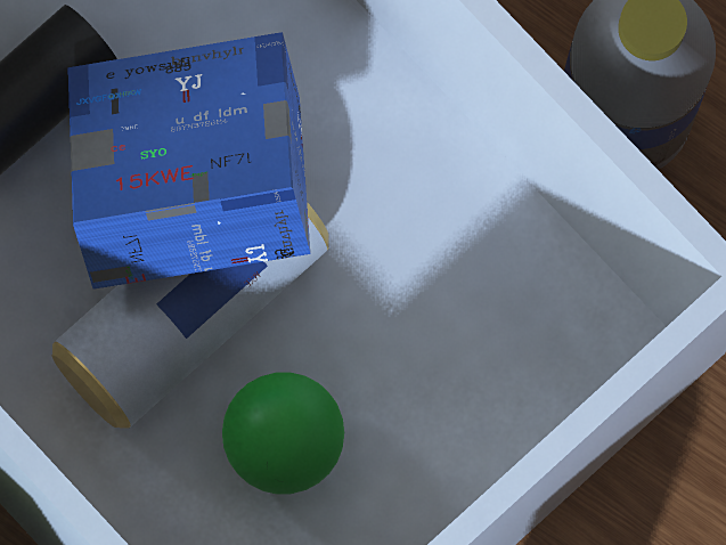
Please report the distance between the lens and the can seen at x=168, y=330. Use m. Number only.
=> 2.78
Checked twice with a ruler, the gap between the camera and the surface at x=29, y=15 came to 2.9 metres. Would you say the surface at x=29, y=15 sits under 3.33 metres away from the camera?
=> Yes
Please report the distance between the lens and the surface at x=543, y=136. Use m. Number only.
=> 2.8
